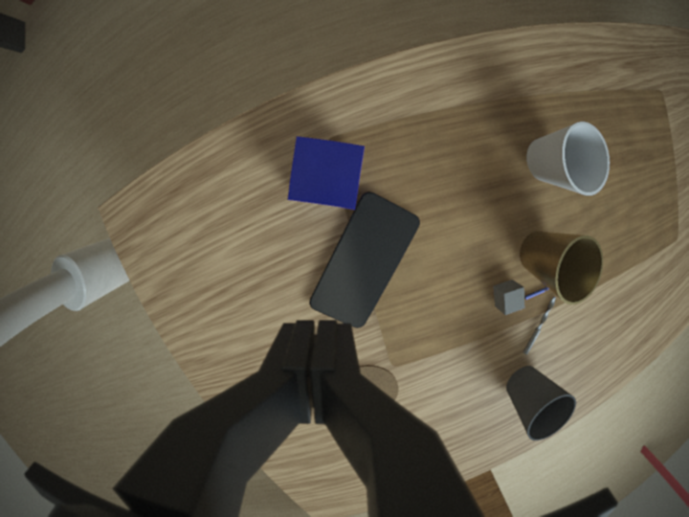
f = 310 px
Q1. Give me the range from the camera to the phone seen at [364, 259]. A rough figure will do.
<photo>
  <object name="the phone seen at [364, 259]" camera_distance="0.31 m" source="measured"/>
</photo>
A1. 0.31 m

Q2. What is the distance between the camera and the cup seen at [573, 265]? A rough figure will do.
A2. About 0.28 m

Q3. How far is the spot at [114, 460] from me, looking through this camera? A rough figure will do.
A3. About 1.15 m

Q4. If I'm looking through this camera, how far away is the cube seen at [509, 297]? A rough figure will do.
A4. About 0.3 m

